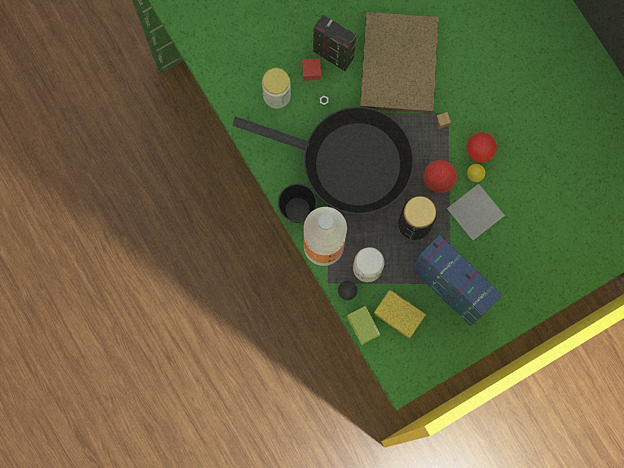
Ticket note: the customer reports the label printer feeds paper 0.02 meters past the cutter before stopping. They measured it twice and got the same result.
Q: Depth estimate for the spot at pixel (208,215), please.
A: about 4.06 meters
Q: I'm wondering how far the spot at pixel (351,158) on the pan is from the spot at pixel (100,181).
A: about 1.18 meters
